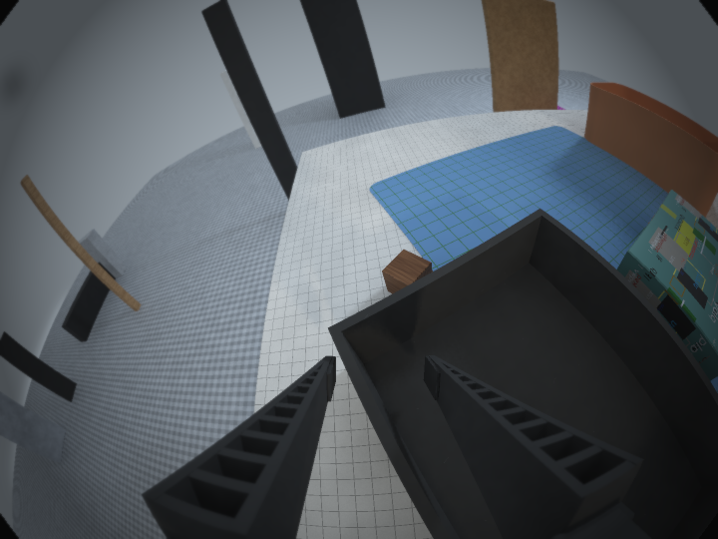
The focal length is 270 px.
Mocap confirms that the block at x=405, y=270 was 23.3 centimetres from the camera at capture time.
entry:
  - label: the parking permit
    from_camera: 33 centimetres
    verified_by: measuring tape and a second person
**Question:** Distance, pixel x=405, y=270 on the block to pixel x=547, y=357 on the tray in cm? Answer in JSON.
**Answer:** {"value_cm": 14.5}

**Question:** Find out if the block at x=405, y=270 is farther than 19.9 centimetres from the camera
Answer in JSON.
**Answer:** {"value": true}

